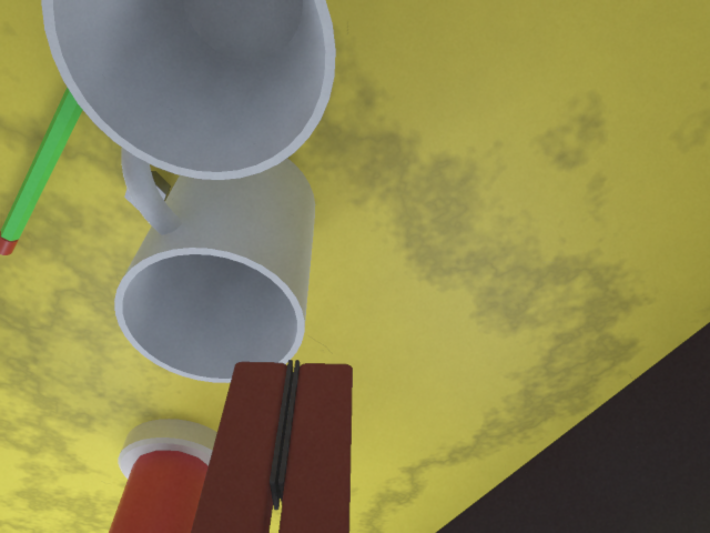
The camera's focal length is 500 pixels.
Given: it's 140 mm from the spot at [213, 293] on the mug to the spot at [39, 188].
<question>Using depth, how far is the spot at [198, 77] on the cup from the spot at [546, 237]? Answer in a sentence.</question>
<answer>From the spot at [198, 77] on the cup to the spot at [546, 237] it is 275 mm.</answer>
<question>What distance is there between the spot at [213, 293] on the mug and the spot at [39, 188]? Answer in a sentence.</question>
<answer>In the real scene, the spot at [213, 293] on the mug and the spot at [39, 188] are separated by 140 mm, point to point.</answer>
